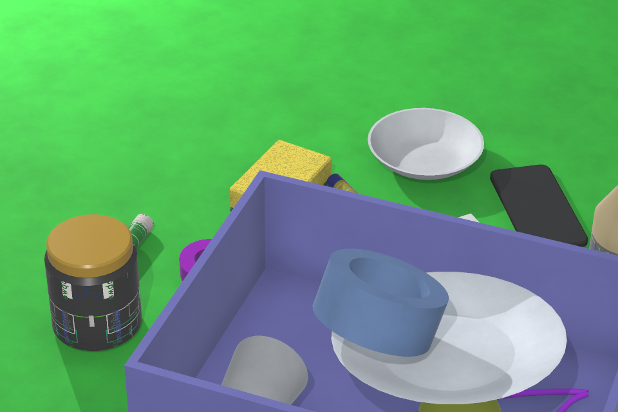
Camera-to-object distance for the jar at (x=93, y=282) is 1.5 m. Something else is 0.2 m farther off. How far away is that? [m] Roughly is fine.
1.7 m
